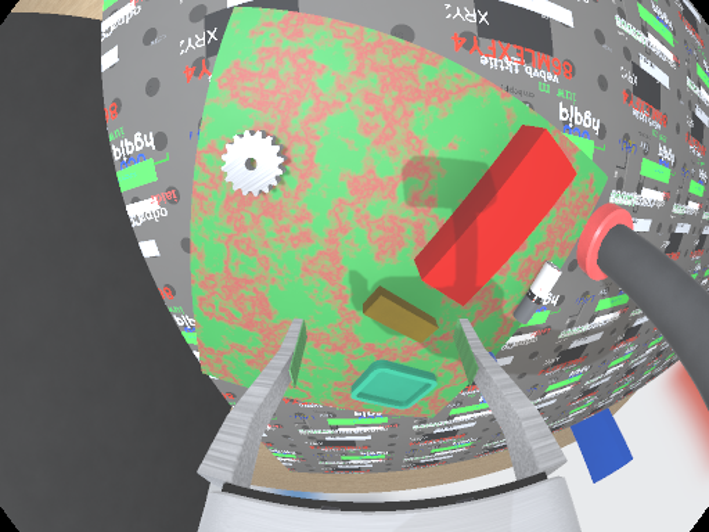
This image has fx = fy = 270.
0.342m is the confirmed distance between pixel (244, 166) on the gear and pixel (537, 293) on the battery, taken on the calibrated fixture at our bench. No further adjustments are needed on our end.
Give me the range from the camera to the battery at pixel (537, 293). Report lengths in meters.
Approximately 0.267m
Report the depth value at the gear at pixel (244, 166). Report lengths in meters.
Approximately 0.203m
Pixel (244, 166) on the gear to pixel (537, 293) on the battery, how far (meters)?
0.342m
